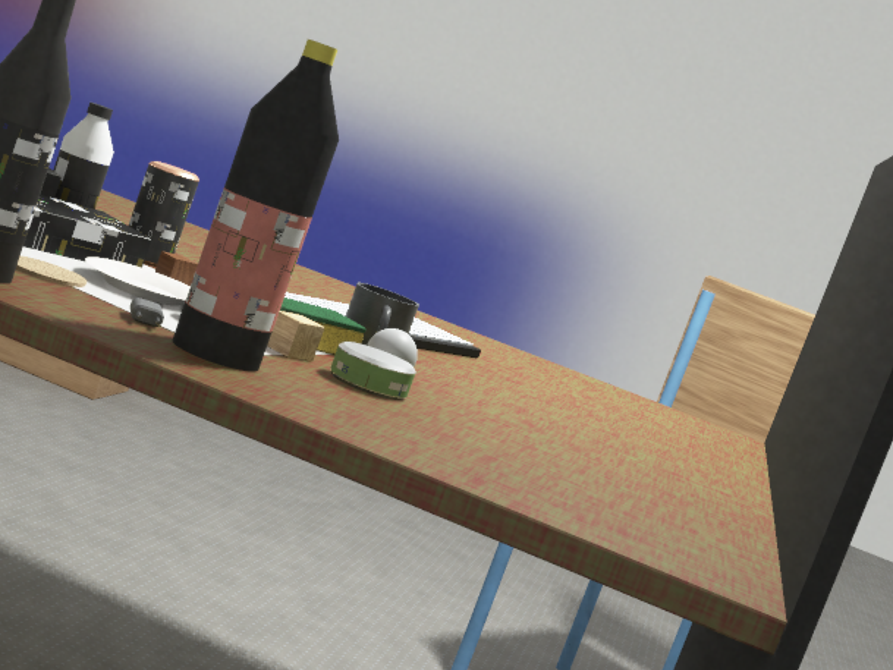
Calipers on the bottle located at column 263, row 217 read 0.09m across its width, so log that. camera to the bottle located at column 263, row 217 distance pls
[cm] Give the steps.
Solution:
Physical size ≈ 9.0 cm (from the question)
Edges: (225, 188), (312, 218)
Size in the image = √((312 - 225)² + (218 - 188)²) = 92 px
Focal length ≈ 1530 px
Distance from the camera = focal length · physical size / size in the image = 1530 · 9.0 / 92 = 149.7 cm
